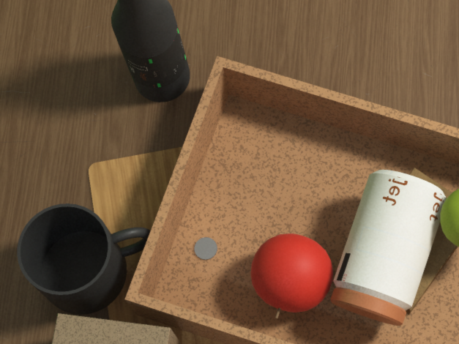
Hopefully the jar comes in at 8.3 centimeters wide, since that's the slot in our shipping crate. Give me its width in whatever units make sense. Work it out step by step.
Distance from the camera: about 111.8 cm
Edges: (349, 233), (427, 259)
Size in pixels = sqrt((427 - 349)^2 + (259 - 233)^2) = 82 px
Focal length: about 1180 px
True size = distance from the camera * size in pixels / focal length = 111.8 * 82 / 1180 = 7.8 cm
